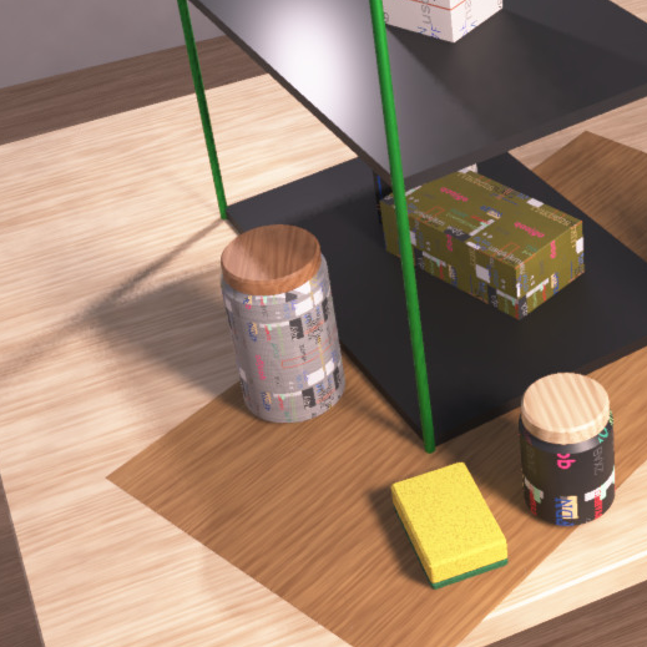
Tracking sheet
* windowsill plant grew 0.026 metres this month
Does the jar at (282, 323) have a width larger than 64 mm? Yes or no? yes
